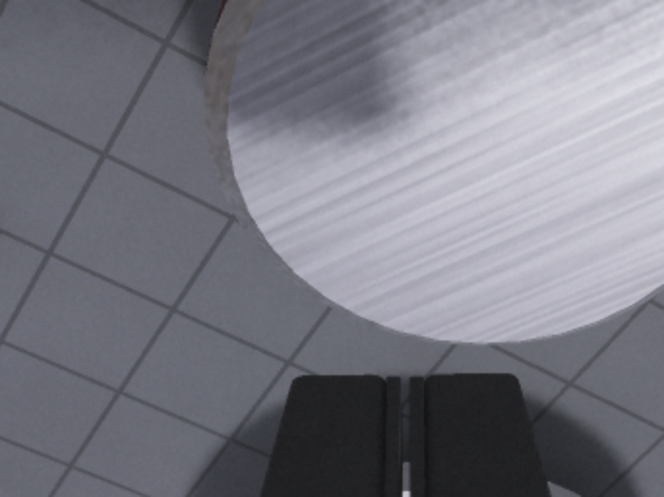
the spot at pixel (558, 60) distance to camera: 17.1 cm
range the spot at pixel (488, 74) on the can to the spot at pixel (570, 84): 1.2 cm
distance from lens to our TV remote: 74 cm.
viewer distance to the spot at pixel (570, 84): 17.3 cm
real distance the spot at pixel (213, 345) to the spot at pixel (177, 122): 5.2 cm
